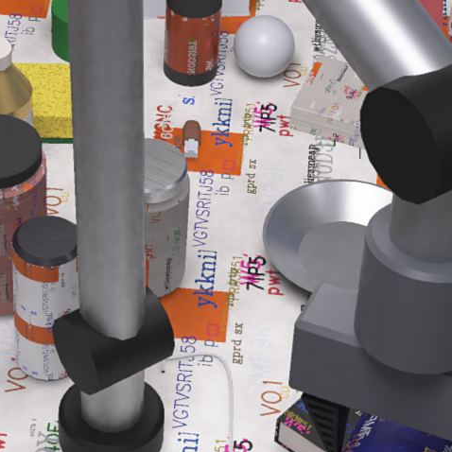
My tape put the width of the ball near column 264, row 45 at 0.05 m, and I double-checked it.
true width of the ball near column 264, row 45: 0.05 m
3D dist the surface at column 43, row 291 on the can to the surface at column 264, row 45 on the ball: 0.38 m
